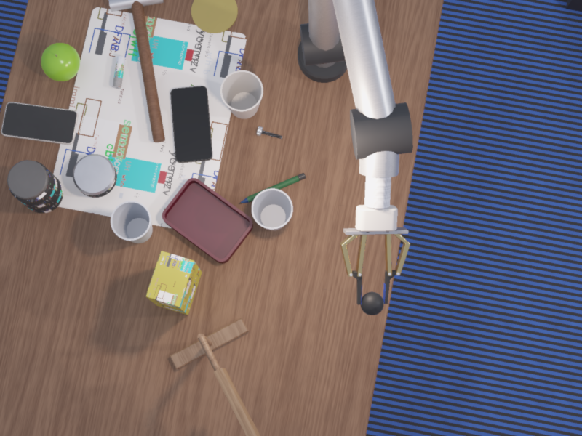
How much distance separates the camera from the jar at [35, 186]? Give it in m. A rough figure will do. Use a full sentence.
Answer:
Along the camera's viewing axis, the jar at [35, 186] is 2.1 m out.
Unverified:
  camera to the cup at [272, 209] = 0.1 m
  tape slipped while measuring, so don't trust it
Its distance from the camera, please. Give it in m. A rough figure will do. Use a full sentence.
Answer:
The z-distance from the camera to the cup at [272, 209] is 2.2 m.
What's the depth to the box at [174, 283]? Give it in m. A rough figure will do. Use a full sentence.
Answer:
The box at [174, 283] sits 2 m from the camera.
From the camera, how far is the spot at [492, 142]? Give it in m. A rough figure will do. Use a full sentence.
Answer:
The camera sees the spot at [492, 142] at a depth of 3.1 m.
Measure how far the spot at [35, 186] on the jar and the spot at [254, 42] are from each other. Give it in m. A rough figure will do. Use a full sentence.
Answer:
Measured point to point, the spot at [35, 186] on the jar and the spot at [254, 42] are 0.5 m apart.
